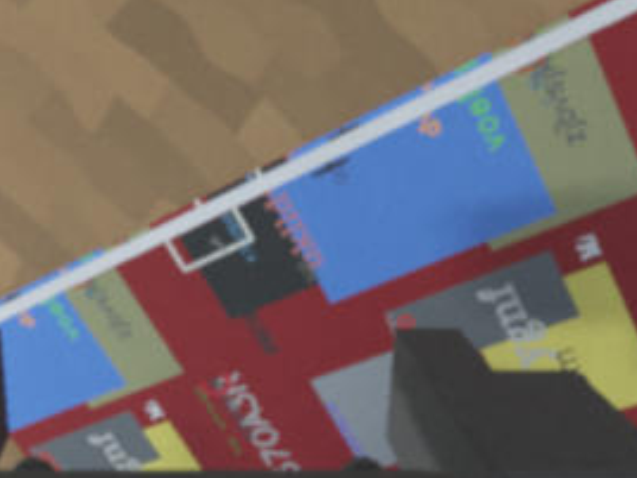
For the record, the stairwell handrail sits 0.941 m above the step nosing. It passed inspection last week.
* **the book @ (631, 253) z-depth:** 0.143 m.
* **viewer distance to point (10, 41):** 0.165 m.
